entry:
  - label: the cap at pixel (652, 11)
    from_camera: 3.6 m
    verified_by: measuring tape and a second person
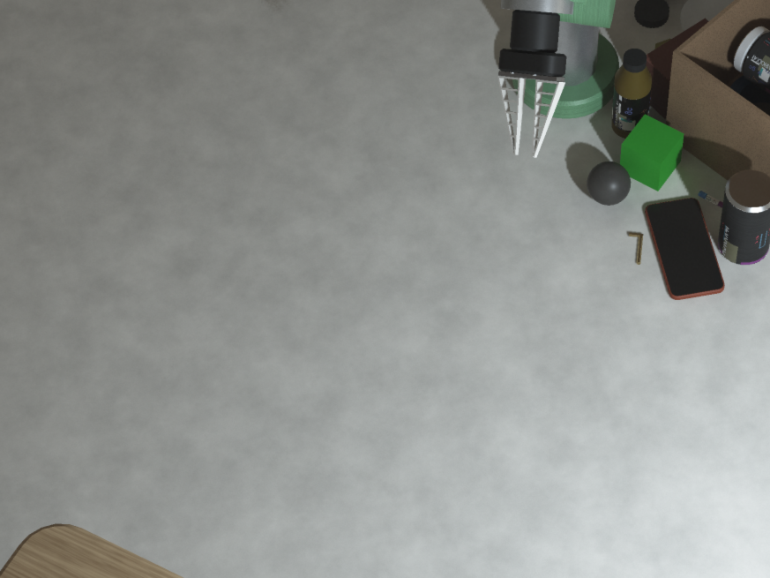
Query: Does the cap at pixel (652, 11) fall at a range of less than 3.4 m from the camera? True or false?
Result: False.
